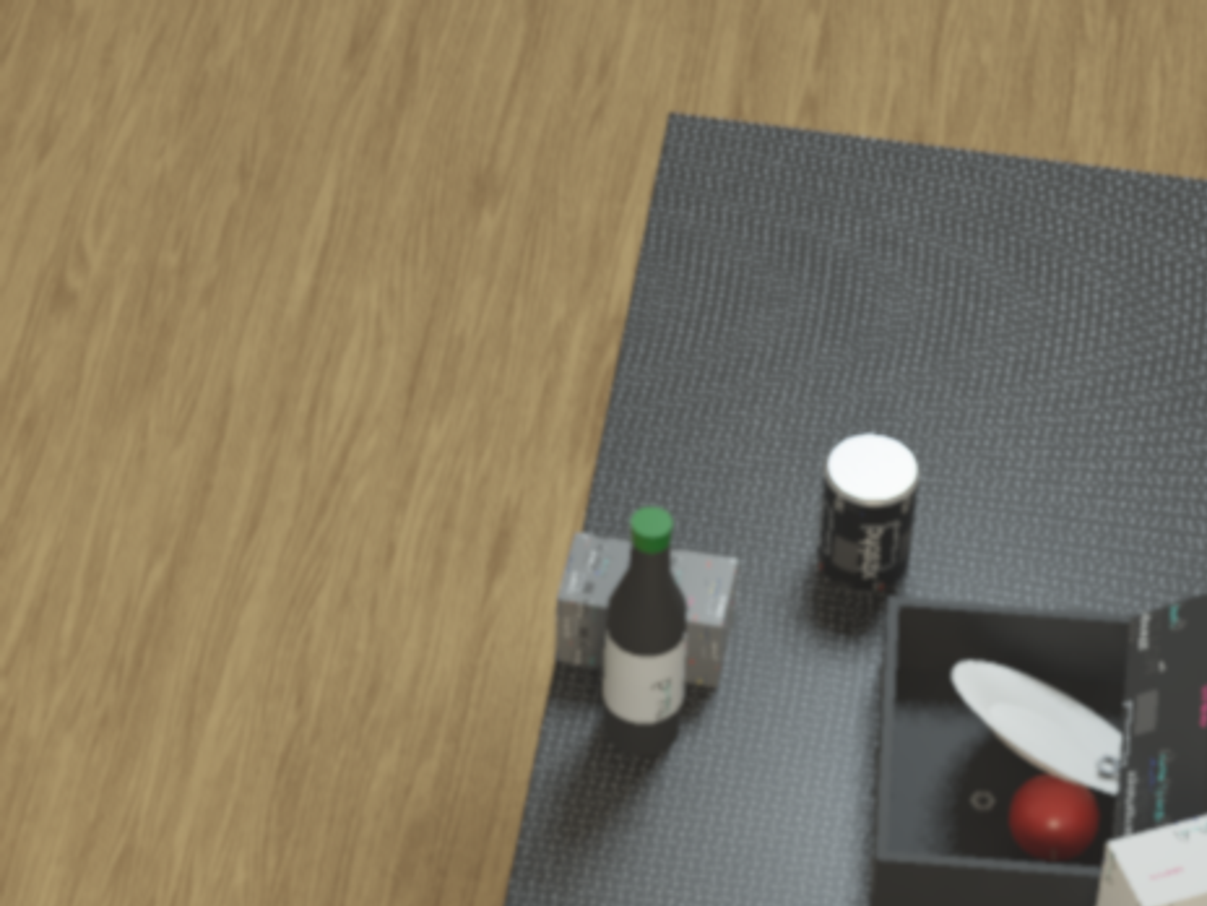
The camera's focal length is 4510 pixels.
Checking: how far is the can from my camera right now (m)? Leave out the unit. 3.5
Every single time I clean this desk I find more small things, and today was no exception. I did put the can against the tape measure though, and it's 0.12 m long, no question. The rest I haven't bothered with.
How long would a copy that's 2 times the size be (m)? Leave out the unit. 0.24
